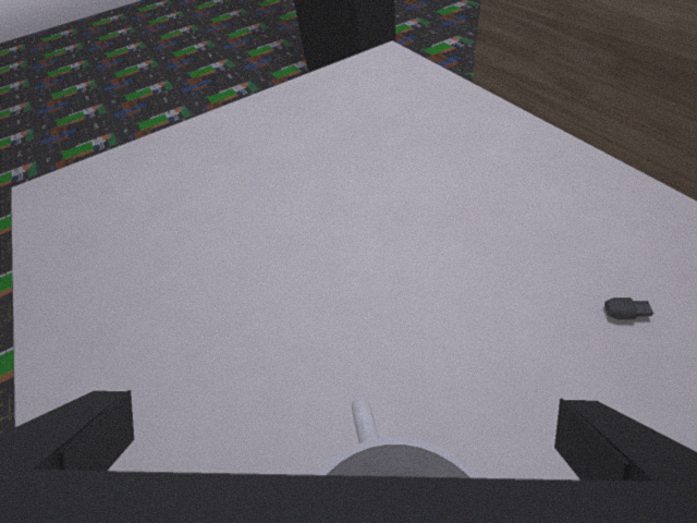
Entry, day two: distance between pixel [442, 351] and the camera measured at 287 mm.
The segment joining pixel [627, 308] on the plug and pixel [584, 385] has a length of 64 mm.
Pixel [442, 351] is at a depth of 287 mm.
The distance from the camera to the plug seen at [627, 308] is 281 mm.
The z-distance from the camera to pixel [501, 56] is 681 mm.
